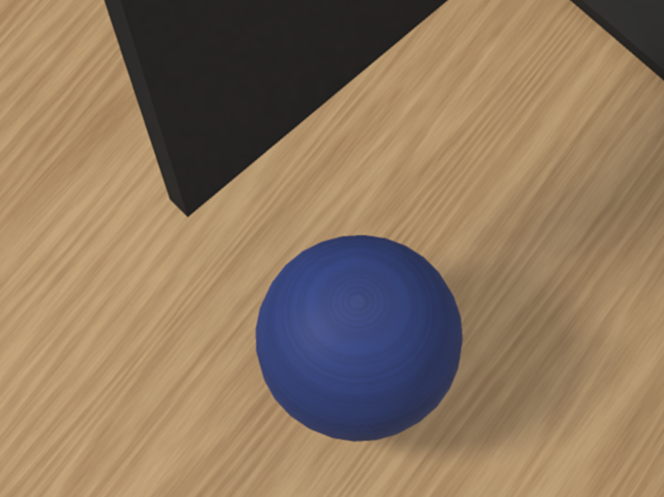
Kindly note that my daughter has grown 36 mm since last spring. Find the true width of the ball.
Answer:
64 mm
